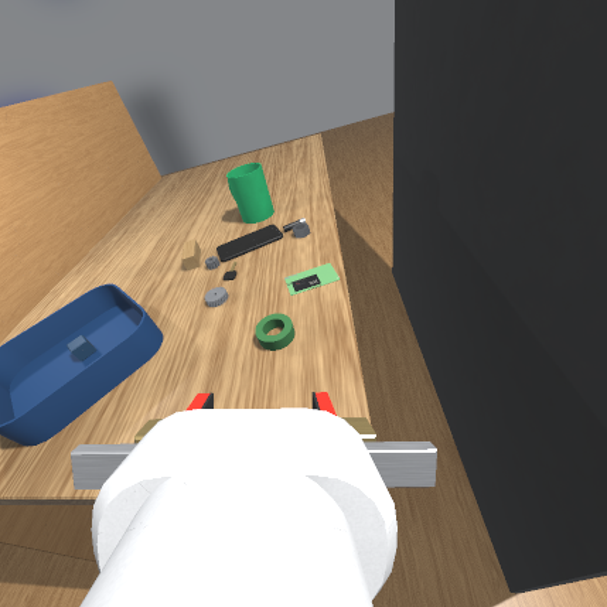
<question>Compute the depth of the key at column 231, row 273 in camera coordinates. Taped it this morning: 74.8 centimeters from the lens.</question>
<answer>74.8 centimeters</answer>
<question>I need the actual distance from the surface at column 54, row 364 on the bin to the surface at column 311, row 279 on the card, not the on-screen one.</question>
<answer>Around 63.1 centimeters</answer>
